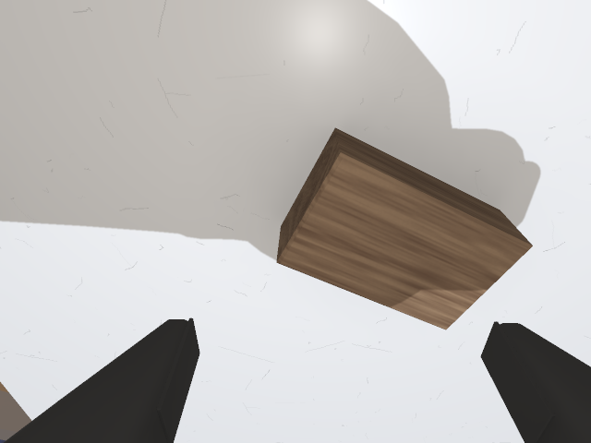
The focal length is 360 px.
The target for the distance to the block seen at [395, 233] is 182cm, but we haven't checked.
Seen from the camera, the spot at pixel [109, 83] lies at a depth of 11cm.
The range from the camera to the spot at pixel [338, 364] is 18cm.
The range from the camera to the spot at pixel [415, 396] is 19cm.
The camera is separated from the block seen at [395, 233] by 11cm.
